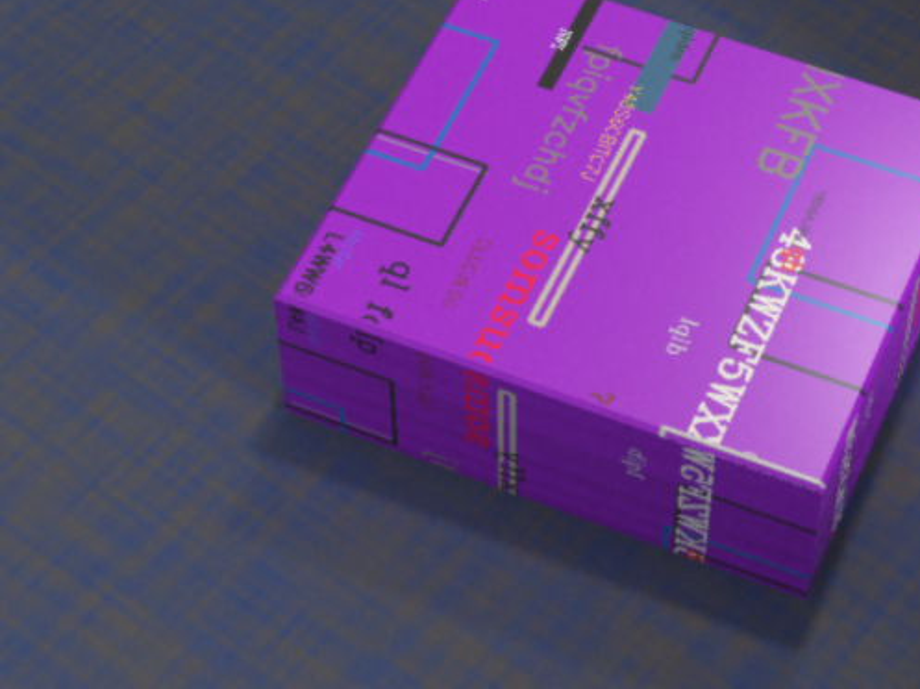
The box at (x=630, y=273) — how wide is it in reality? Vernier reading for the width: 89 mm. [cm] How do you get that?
Physical span = 8.9 cm (from the question)
There's nothing to calculate: the width is 8.9 cm.
